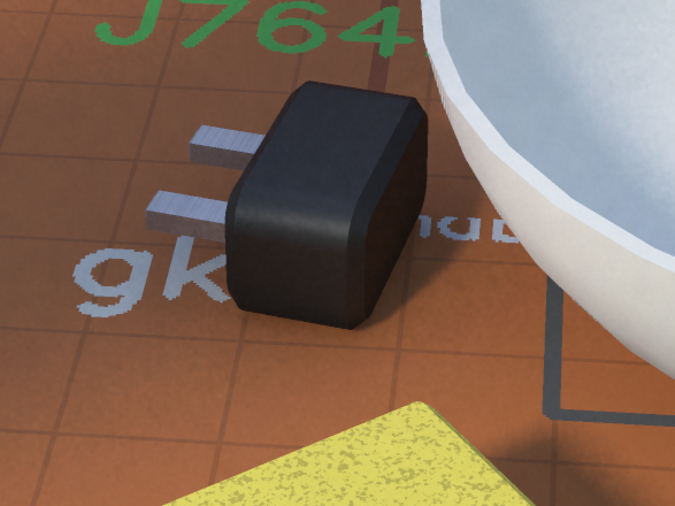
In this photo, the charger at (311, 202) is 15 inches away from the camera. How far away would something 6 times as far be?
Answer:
90 inches
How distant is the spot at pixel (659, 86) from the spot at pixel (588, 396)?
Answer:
2.9 inches
